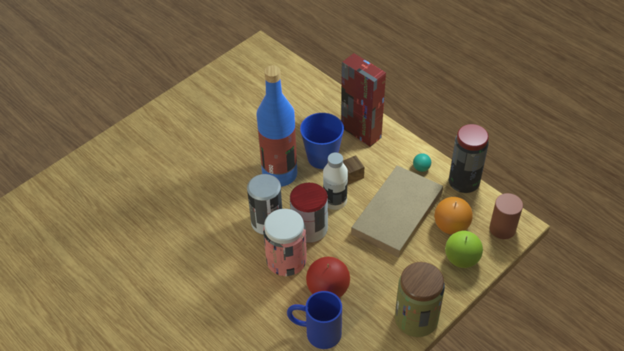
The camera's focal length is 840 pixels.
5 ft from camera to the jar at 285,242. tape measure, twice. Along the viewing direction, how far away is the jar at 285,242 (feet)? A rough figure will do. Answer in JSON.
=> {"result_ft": 5}
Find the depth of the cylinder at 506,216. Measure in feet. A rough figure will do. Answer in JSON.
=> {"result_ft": 5}
